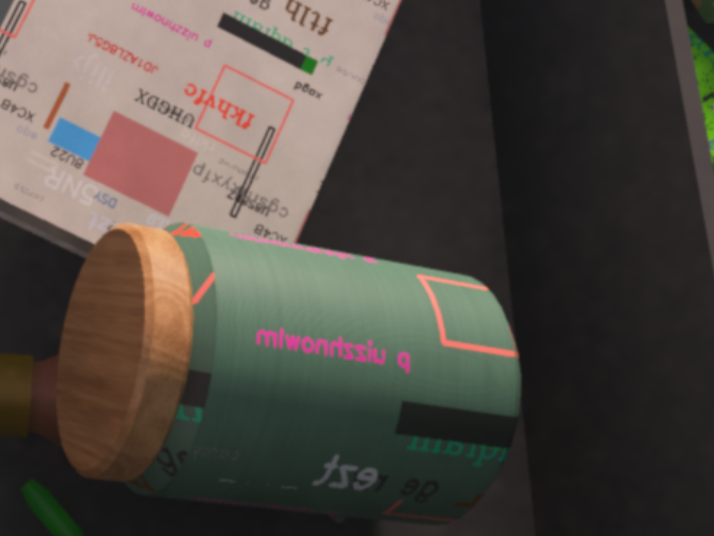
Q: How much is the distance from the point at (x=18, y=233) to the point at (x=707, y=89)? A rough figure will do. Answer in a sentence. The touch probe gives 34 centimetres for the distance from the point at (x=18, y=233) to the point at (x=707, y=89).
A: The direct distance between the point at (x=18, y=233) and the point at (x=707, y=89) works out to 34 centimetres.
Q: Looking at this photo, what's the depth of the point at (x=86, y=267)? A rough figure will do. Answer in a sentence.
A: The range from the camera to the point at (x=86, y=267) is 46 centimetres.
